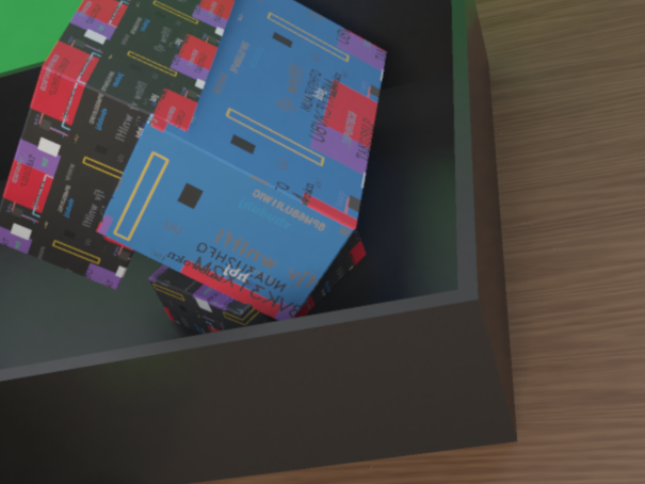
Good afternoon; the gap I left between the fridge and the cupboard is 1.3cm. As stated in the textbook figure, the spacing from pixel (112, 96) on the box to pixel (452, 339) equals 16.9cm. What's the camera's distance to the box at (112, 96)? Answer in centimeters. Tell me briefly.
The depth is 40.7 cm.

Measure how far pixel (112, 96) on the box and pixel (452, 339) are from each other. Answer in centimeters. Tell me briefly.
16.9 cm

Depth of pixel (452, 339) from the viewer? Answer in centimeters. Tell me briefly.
35.5 cm.

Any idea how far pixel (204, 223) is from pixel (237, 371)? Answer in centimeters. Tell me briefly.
Straight line: 8.1 cm.

